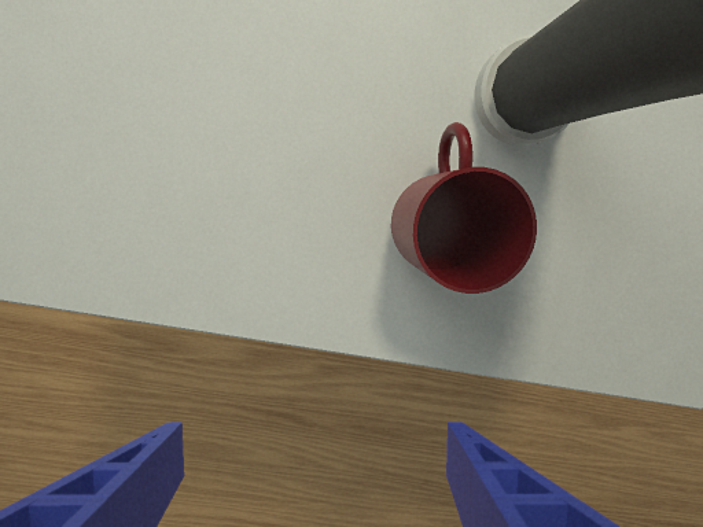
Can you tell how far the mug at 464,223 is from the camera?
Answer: About 40.8 cm.
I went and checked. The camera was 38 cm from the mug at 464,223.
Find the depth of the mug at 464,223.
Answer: 38 cm.
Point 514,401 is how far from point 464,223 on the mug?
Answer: About 101.7 cm.
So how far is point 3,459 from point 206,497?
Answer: About 53 cm.
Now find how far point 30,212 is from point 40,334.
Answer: About 94.6 cm.
